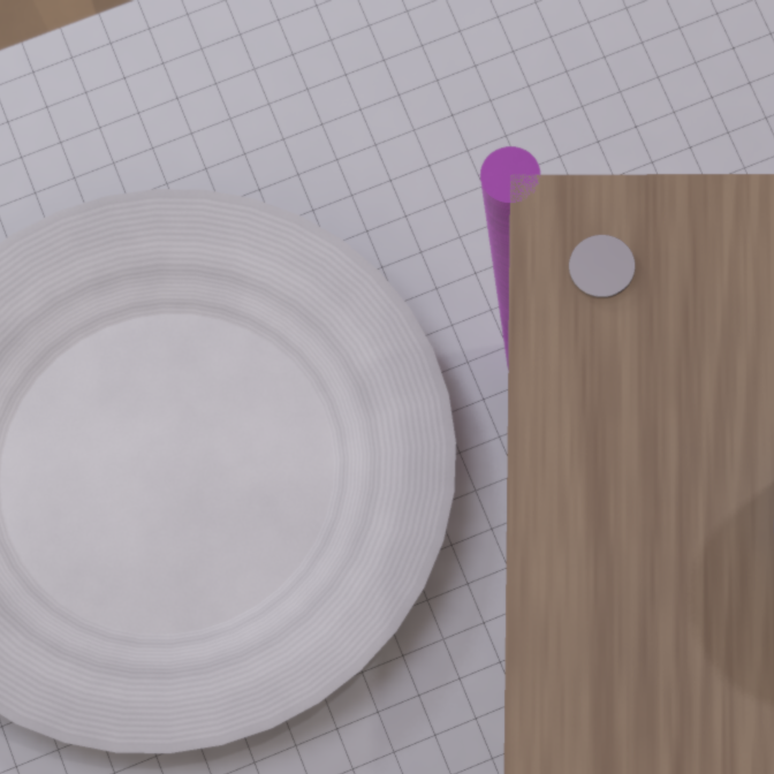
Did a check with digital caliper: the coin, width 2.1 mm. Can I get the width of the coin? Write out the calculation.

2.1 mm can't be right, so I'll go by the picture.
Depth ≈ 84.5 cm
Edge pixels: (569, 266), (634, 266)
Size in pixels = 634 − 569 = 65 px
Focal length ≈ 2630 px
Real size = depth × size in pixels / focal length = 84.5 × 65 / 2630 = 2.1 cm
